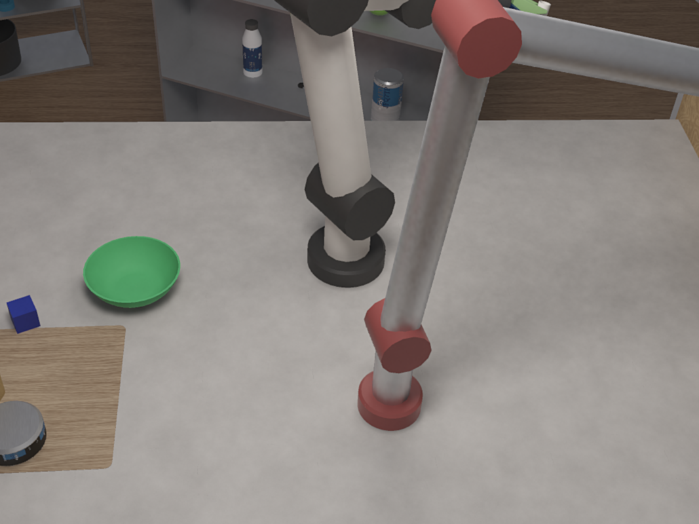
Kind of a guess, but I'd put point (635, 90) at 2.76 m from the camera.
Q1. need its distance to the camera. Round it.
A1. About 3.33 m.

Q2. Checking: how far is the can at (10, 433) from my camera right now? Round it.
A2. Looks like 1.25 m.

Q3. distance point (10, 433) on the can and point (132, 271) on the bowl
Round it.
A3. Close to 0.35 m.

